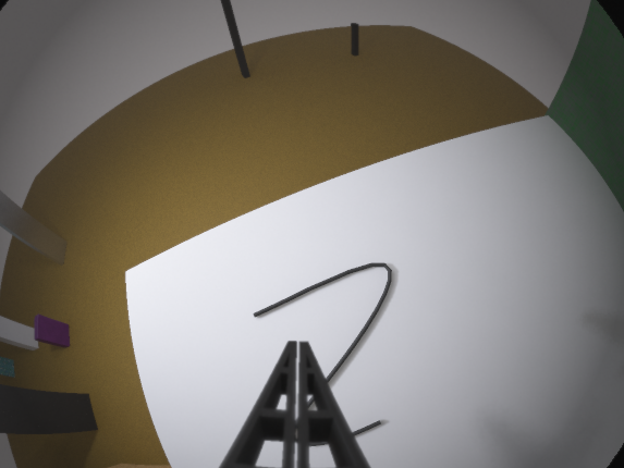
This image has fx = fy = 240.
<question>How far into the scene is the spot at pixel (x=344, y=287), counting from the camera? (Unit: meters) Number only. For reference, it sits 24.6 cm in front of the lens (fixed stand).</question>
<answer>0.246</answer>
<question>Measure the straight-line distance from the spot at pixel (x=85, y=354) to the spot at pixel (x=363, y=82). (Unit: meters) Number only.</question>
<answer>3.233</answer>
